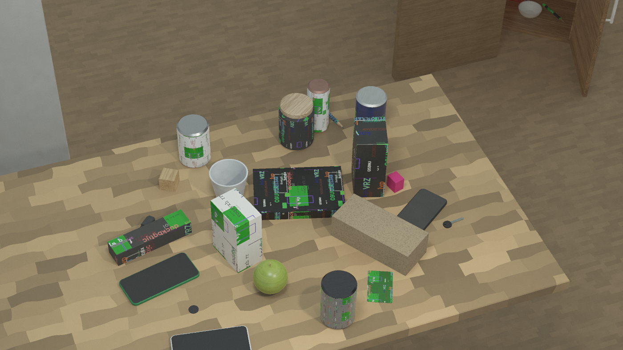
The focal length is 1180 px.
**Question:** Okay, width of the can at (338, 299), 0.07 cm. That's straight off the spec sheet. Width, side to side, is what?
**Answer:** About 0.07 m, going by the photo. Is 0.07 cm a typo?

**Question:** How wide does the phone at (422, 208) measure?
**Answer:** about 0.07 m

